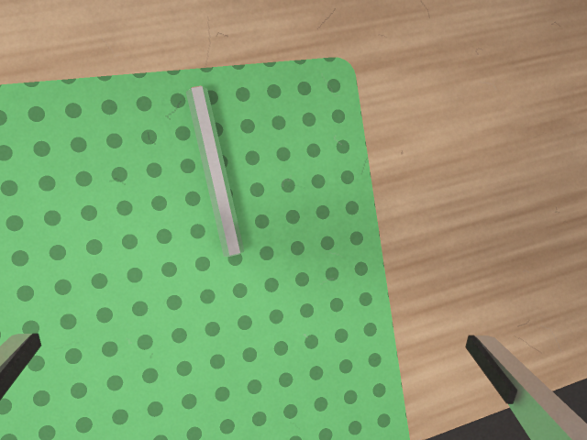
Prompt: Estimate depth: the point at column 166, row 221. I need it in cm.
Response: Roughly 17.4 centimeters from the viewpoint.

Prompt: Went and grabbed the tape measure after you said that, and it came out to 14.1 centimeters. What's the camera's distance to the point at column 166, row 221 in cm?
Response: It's 14.1 centimeters away.

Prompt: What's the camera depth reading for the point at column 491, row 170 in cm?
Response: 17.6 centimeters.

